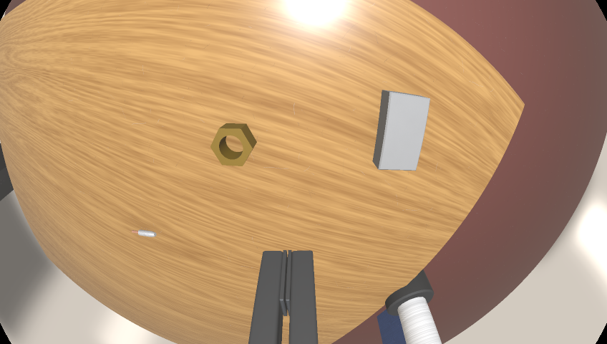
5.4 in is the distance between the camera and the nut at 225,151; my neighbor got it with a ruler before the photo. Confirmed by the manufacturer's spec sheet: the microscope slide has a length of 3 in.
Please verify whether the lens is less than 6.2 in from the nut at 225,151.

yes

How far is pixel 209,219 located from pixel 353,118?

~5.8 in

